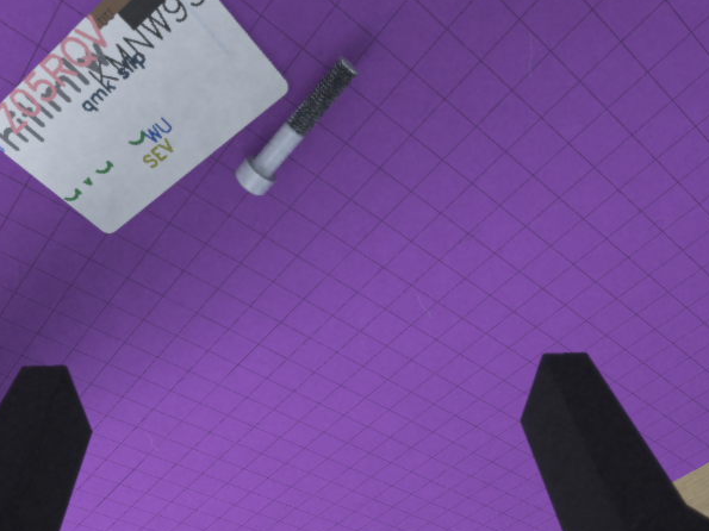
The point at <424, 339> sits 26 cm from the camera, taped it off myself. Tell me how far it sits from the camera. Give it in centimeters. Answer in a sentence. The depth is 26 centimeters.
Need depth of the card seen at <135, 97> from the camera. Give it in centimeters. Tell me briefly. 17.6 centimeters from the camera.
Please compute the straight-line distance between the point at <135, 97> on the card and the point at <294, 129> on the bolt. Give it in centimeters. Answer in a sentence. It comes to 5.2 centimeters.
